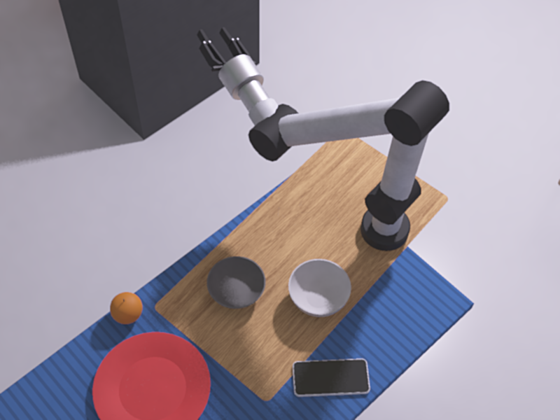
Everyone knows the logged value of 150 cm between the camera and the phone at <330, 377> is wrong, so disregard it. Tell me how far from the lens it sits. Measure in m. 1.72 m
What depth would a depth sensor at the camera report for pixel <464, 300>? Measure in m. 1.84 m
